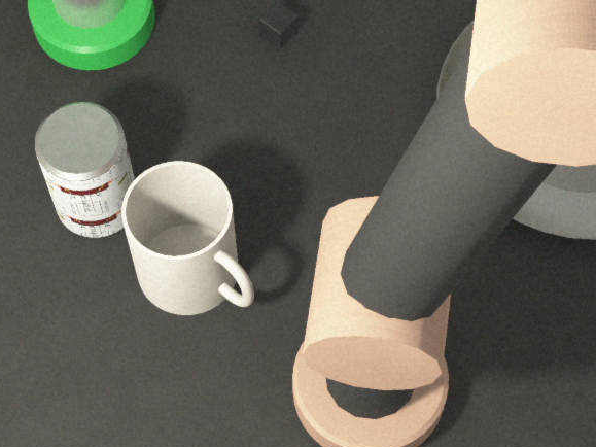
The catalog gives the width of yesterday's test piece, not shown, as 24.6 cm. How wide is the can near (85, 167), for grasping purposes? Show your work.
Depth ≈ 113.3 cm
Edge pixels: (46, 180), (128, 159)
Size in the image = √((128 - 46)² + (180 - 159)²) = 85 px
Focal length ≈ 1380 px
Physical size = depth × size in the image / focal length = 113.3 × 85 / 1380 = 7.0 cm
